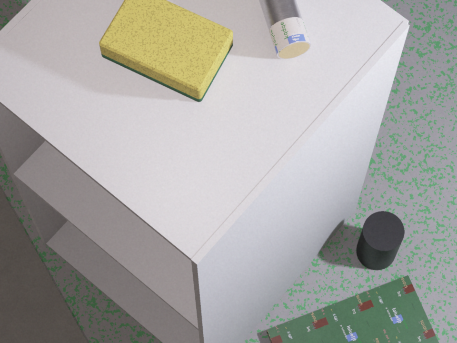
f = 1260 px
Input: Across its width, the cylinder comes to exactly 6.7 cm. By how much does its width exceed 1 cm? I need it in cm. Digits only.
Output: 5.7
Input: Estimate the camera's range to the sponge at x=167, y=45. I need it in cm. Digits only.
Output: 152.2
